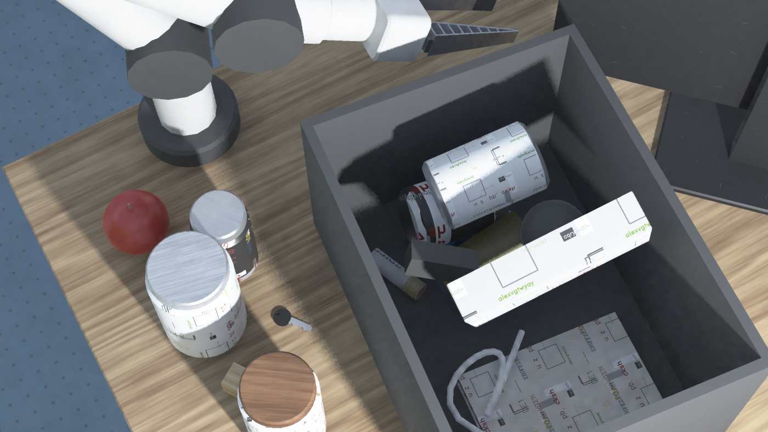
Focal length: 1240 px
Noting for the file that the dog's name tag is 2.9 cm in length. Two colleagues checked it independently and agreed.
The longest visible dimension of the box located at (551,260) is 19 cm.
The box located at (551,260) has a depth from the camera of 112 cm.
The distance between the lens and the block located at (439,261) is 119 cm.
